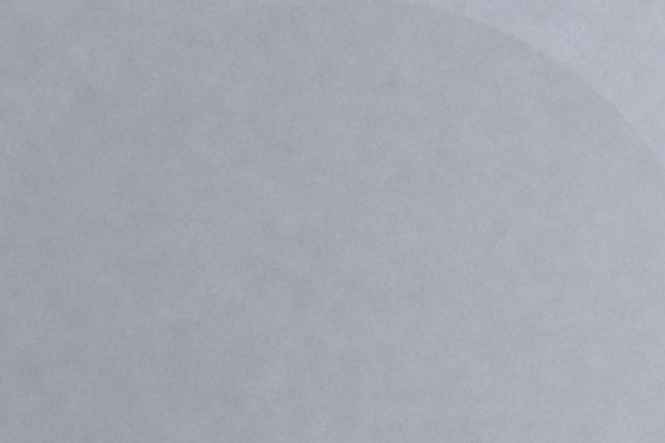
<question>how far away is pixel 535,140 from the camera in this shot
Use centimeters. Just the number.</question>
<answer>102.2</answer>
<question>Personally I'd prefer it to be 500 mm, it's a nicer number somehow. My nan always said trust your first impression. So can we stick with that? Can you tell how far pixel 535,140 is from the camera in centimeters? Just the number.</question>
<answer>102.2</answer>
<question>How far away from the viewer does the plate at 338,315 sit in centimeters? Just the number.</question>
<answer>100.9</answer>
